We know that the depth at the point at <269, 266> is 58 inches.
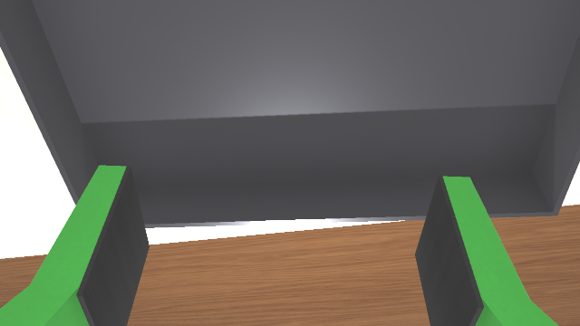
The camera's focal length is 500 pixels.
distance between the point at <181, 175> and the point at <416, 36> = 7 inches.
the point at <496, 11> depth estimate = 11 inches.
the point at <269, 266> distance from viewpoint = 58 inches.
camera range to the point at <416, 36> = 11 inches.
